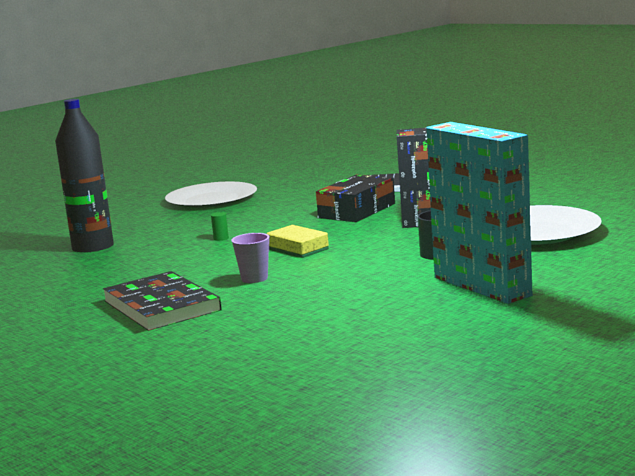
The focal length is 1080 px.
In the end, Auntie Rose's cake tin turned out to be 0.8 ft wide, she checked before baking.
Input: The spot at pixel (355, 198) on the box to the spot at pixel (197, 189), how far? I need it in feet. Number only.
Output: 1.7
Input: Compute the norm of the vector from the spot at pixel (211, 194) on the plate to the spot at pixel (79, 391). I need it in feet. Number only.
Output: 3.7
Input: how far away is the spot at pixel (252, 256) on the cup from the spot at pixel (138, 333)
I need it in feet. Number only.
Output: 0.9
